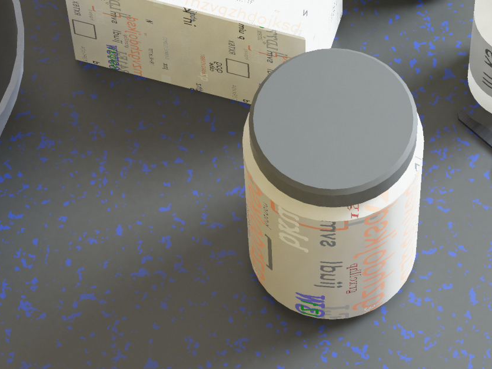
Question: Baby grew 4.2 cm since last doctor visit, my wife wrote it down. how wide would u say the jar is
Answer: Roughly 7.7 cm.

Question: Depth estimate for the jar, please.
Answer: That's 107.1 cm.

